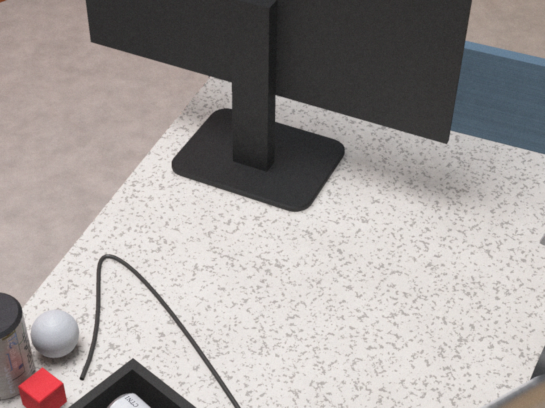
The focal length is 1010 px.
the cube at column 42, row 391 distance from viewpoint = 113 centimeters
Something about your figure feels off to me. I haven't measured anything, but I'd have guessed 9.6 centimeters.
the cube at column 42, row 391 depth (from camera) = 113 centimeters
